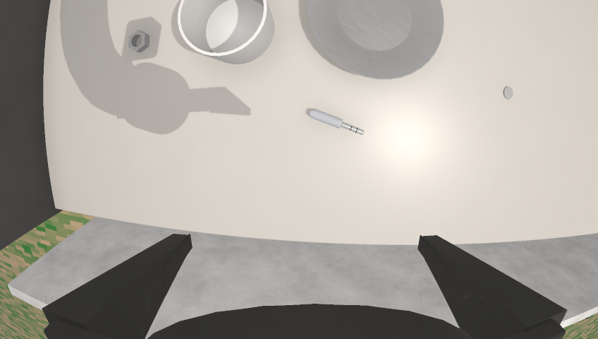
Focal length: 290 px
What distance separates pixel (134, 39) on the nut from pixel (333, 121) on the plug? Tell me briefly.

approx 283 millimeters

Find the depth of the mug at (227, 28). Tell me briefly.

315 millimeters, roughly.

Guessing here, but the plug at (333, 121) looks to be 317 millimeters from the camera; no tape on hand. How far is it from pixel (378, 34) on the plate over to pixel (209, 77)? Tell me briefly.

They're about 215 millimeters apart.

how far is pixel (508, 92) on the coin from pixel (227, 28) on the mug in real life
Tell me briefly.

Roughly 396 millimeters in a straight line.

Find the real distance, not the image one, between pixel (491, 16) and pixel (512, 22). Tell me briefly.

41 millimeters or so.

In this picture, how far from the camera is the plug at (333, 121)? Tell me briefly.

About 338 millimeters from the camera.

